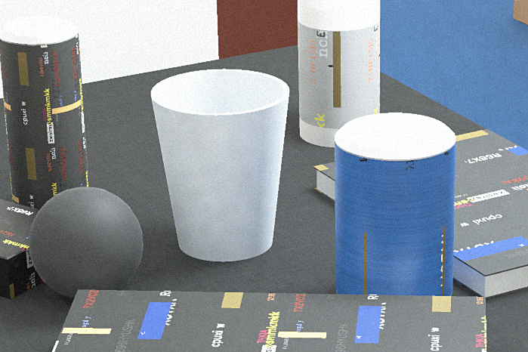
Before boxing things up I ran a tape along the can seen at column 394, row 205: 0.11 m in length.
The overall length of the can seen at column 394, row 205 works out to 0.11 m.
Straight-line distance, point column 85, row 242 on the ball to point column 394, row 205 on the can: 0.18 m.
